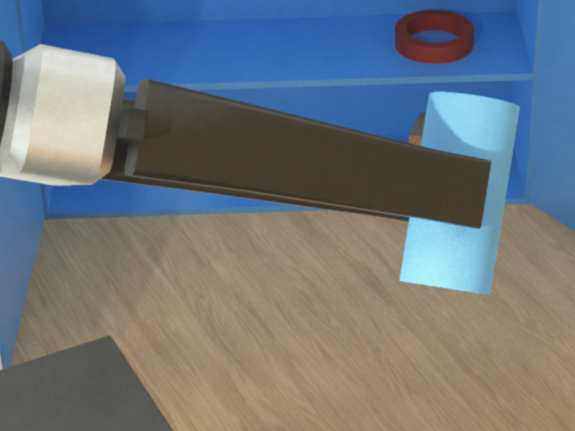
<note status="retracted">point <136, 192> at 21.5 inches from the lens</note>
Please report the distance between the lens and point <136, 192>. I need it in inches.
Approximately 90.5 inches

